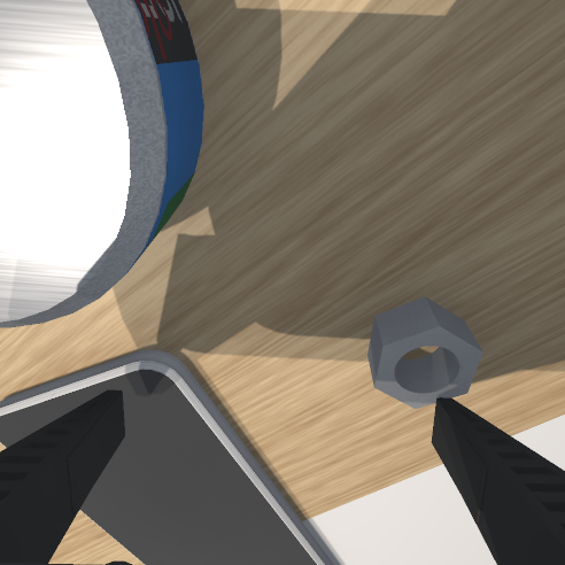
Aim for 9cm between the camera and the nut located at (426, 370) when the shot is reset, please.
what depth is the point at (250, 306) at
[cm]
11.3cm or so.

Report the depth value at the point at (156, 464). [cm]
Looks like 14.1cm.

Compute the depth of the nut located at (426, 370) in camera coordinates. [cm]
Estimated at 11.6cm.

